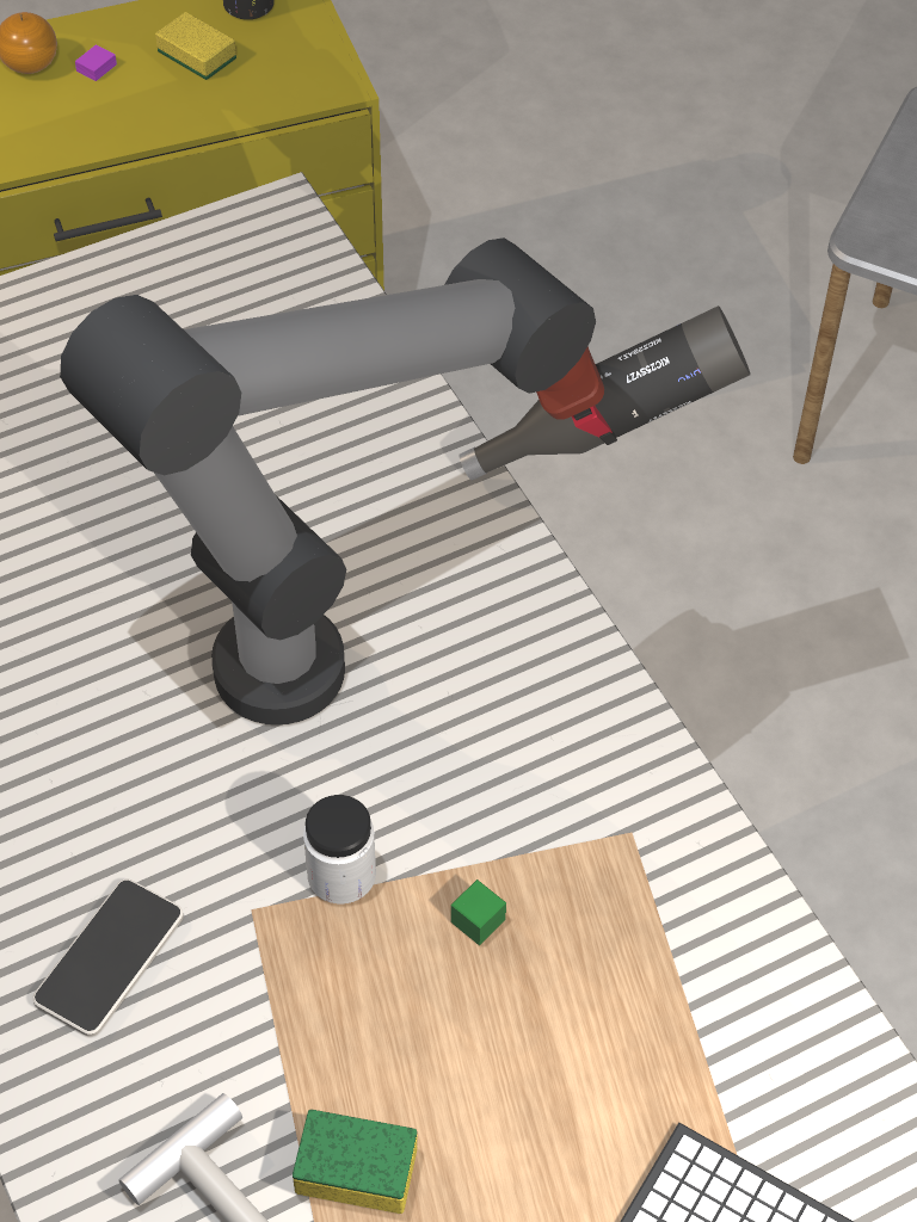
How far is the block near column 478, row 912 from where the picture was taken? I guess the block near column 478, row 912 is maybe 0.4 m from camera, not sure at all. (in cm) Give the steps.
True size ≈ 4.7 cm
Endpoints: (459, 930), (495, 894)
Size in pixels = sqrt((495 - 459)^2 + (930 - 894)^2) = 51 px
Focal length ≈ 2160 px
Depth = focal length * true size / size in pixels = 2160 * 4.7 / 51 = 199.1 cm
